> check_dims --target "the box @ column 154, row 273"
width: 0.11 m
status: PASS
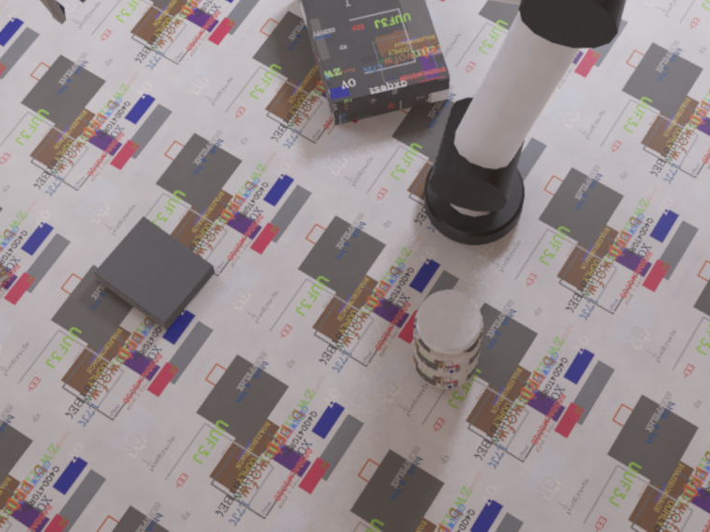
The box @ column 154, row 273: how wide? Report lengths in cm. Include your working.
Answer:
Real size ~ 11.0 cm, as given
There's nothing to calculate: the width is 11.0 cm.
